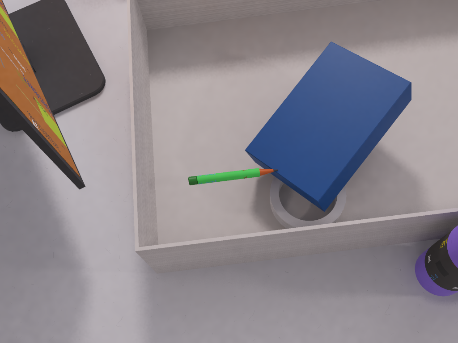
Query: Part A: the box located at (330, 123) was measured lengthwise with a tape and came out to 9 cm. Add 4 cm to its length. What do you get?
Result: It works out to 13 cm.
